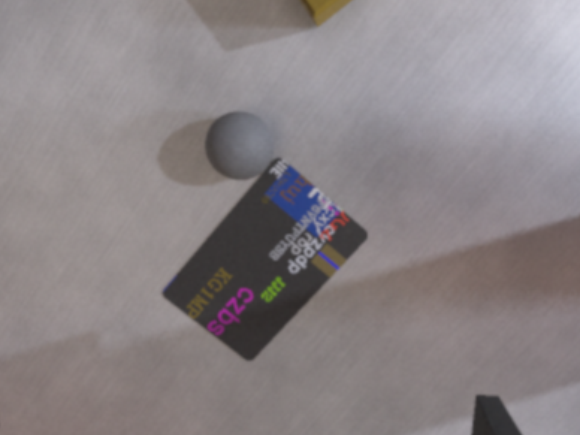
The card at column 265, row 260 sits 0.234 m from the camera.
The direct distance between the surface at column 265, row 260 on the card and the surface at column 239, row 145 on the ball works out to 0.061 m.
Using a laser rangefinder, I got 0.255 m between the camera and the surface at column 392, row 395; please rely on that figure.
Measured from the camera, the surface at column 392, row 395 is 0.255 m away.
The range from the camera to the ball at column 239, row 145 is 0.201 m.
